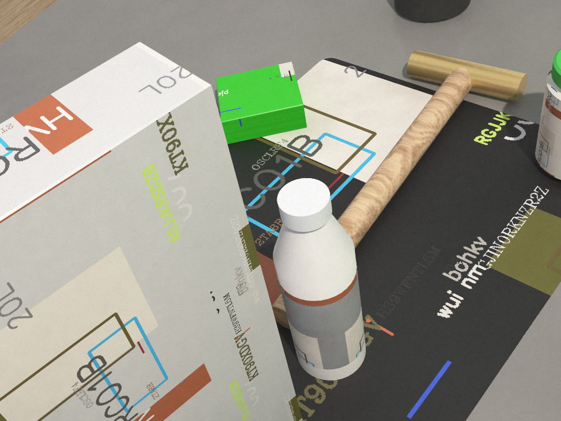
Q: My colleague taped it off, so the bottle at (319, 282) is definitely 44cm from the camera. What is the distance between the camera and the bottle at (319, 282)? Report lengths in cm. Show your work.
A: Depth ≈ 44.0 cm (your figure)
So the depth is 44.0 cm.
